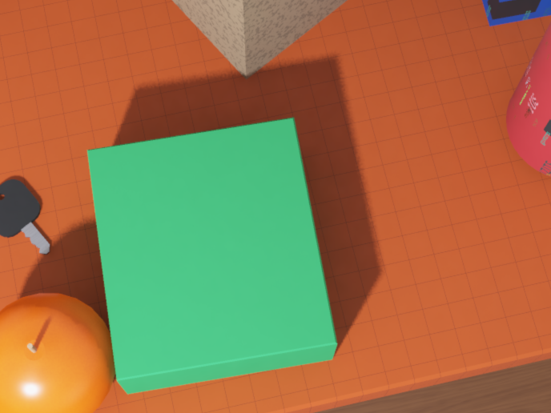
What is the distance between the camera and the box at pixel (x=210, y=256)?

Roughly 55.1 centimeters.

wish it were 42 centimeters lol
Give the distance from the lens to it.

Somewhere near 55.1 centimeters.

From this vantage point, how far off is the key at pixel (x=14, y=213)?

Approximately 60.1 centimeters.

